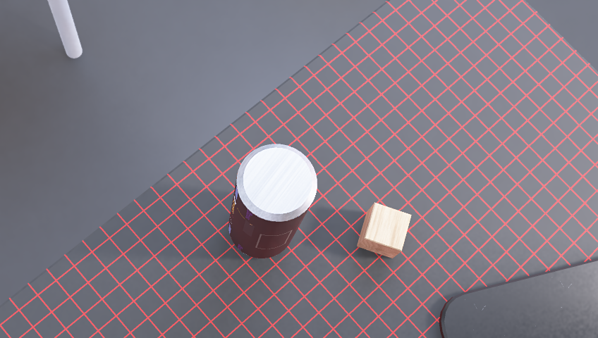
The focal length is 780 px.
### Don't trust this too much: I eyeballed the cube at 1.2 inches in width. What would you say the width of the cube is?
1.3 inches

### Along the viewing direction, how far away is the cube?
24.2 inches

